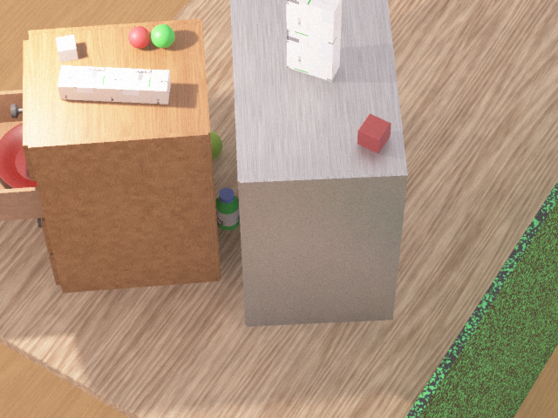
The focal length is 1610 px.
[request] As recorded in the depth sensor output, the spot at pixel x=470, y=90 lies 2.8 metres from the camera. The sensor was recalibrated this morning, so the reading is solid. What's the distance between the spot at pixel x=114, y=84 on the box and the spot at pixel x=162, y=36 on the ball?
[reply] ~0.11 metres
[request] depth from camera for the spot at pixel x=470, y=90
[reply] 2.8 metres
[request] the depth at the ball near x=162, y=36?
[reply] ~2.32 metres
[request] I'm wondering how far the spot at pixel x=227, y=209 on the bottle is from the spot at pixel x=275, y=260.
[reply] ~0.24 metres
